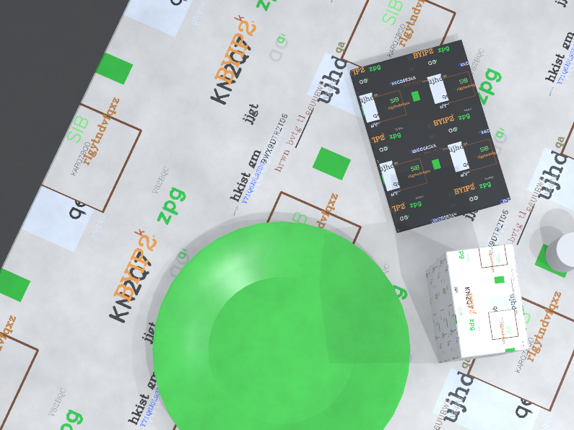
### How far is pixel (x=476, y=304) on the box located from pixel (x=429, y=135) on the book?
about 0.243 m

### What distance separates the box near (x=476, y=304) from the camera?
about 1.154 m

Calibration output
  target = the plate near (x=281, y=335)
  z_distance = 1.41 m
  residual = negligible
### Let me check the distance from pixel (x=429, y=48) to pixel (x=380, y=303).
about 0.285 m

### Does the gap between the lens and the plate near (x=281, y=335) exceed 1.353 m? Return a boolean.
true

